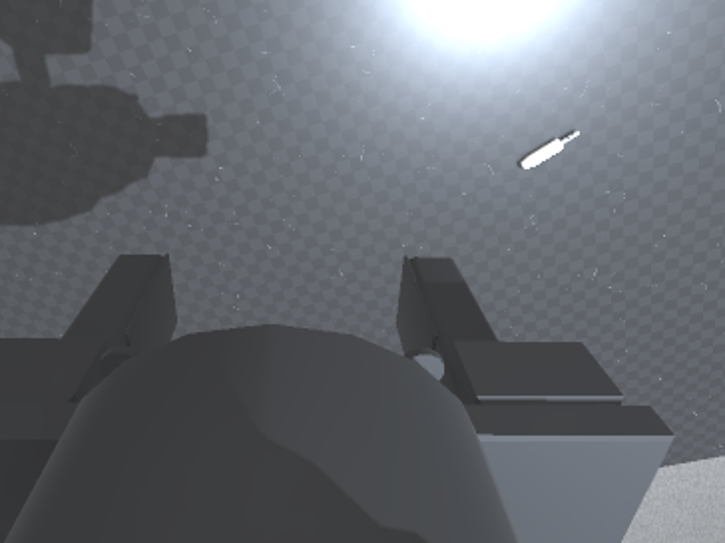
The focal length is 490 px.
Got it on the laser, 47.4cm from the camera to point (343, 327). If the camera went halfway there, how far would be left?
23.7cm
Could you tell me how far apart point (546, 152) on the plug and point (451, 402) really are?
36.9cm
